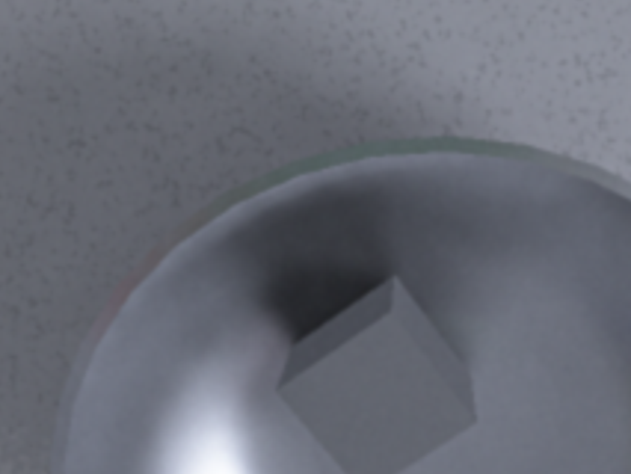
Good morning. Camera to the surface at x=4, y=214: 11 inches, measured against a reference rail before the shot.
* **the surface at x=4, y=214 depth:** 11 inches
